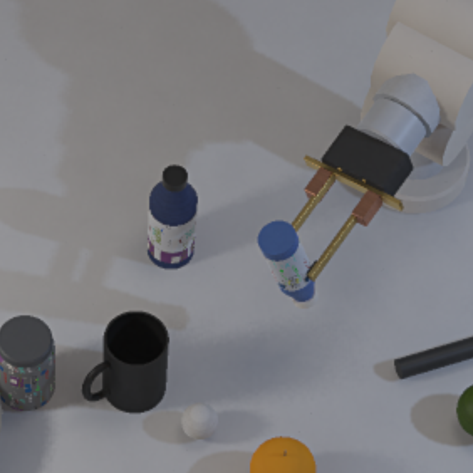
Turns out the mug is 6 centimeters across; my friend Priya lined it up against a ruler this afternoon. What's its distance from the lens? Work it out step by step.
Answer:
True span = 6.0 cm (your figure)
Endpoints: (102, 352), (167, 371)
Span in the image = sqrt((167 - 102)^2 + (371 - 352)^2) = 68 px
Focal length: about 2720 px
Distance = focal length * true span / span in the image = 2720 * 6.0 / 68 = 240.0 cm
